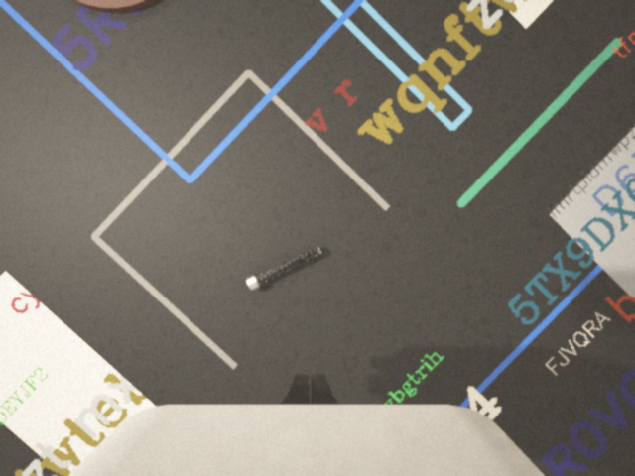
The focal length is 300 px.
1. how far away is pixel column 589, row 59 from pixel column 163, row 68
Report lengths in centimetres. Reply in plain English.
I get 24.9 cm.
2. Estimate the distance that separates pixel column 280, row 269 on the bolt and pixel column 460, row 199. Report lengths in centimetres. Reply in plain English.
The distance is about 11.4 cm.
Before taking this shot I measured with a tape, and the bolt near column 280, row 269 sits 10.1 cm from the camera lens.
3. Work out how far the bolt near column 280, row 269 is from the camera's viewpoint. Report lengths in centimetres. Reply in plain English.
According to the information above, 10.1 cm.
